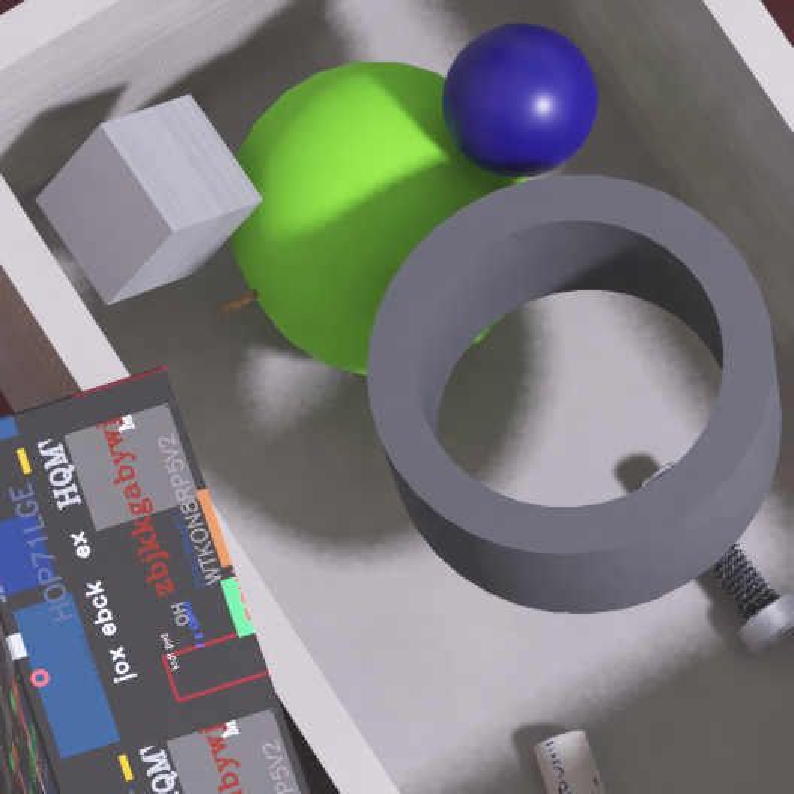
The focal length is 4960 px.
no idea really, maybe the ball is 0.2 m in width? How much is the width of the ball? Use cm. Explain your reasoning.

Distance ≈ 126.8 cm
Edge pixels: (464, 156), (575, 45)
Apparent size = sqrt((575 - 464)^2 + (156 - 45)^2) = 157 px
Actual size = distance * apparent size / focal length = 126.8 * 157 / 4960 = 4.0 cm
